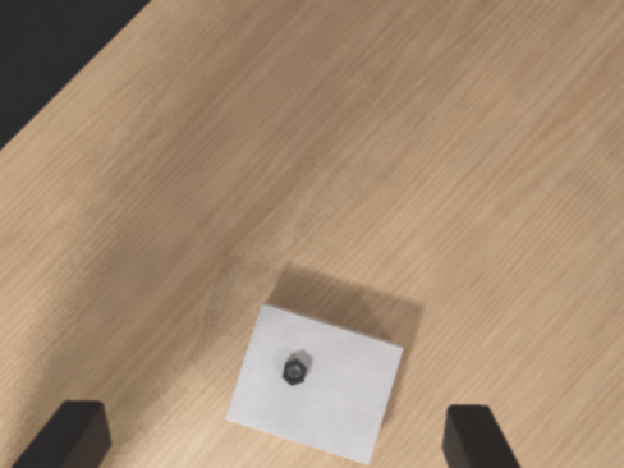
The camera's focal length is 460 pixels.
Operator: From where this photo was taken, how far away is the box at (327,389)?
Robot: That's 0.388 m.
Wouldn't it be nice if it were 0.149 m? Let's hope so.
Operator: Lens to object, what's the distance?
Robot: It's about 0.388 m away.
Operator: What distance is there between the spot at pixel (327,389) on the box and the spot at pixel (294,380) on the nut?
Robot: Roughly 0.031 m in a straight line.
